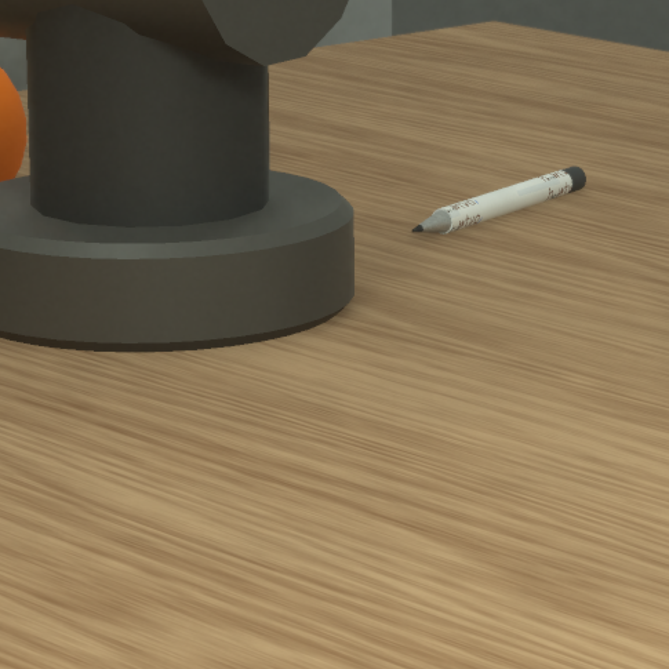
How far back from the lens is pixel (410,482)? 101 cm
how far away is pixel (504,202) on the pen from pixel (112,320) 23 cm
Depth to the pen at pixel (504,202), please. 134 cm
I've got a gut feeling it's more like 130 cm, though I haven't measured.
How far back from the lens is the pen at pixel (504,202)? 134 cm
